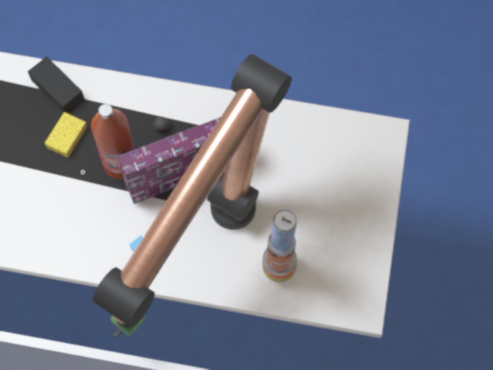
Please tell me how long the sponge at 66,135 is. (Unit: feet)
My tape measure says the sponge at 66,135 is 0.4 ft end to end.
0.4 ft.
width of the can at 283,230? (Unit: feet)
0.2 ft.
